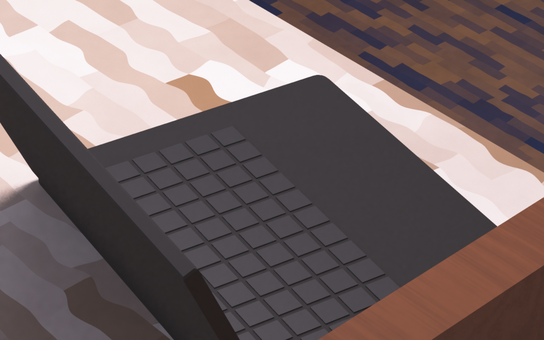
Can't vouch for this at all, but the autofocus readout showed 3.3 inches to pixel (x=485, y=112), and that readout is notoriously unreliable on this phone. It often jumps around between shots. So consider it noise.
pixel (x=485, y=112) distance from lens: 113.7 inches.
